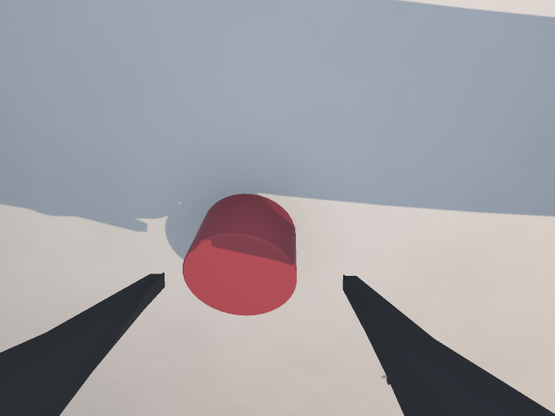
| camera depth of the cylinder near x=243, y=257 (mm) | 119 |
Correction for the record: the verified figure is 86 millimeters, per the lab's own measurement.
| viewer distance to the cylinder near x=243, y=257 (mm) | 86 |
